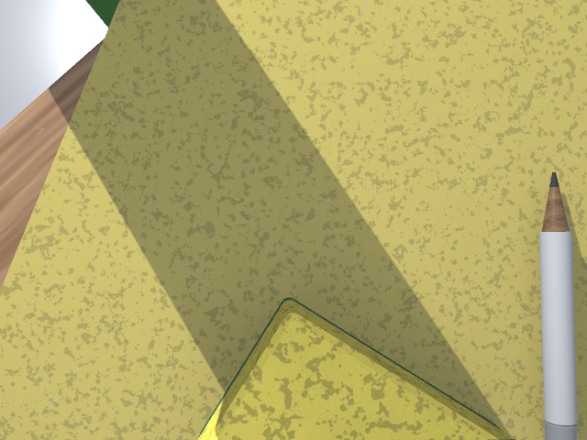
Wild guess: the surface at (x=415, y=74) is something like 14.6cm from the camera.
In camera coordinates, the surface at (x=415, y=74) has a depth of 20.5cm.
